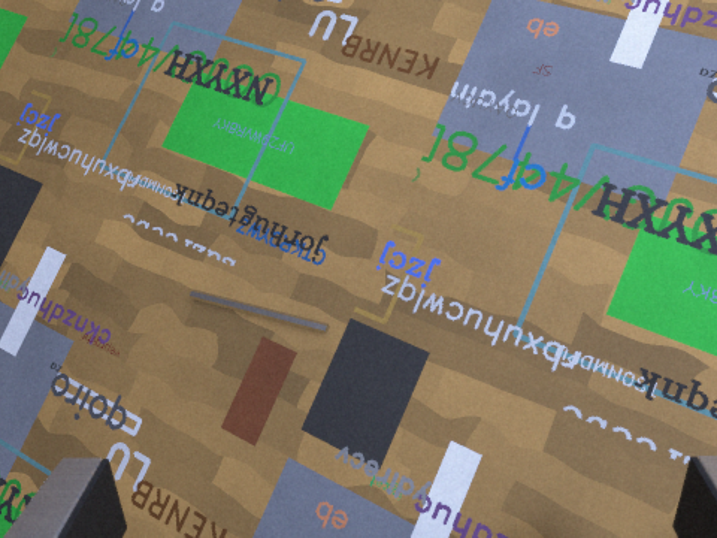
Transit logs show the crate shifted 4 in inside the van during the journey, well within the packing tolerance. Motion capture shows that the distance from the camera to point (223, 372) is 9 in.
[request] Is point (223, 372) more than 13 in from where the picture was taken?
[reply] No
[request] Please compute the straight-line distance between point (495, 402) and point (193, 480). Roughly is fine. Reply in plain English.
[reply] Point (495, 402) and point (193, 480) are 4 in apart.
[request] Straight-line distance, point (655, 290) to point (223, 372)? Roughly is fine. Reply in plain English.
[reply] In the real scene, point (655, 290) and point (223, 372) are separated by 6 in, point to point.
